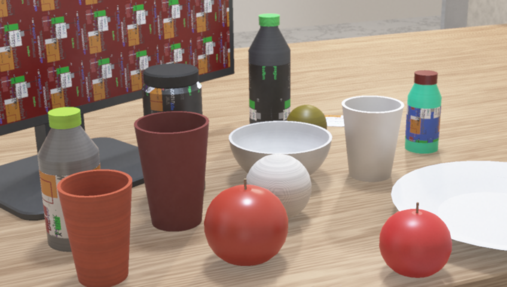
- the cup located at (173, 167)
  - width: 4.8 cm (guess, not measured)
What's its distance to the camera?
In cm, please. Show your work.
Real size ≈ 6.4 cm
Edges: (142, 171), (205, 171)
Size in pixels = 205 − 142 = 63 px
Focal length ≈ 740 px
Depth = focal length × real size ÷ size in pixels = 740 × 6.4 ÷ 63 = 75.2 cm
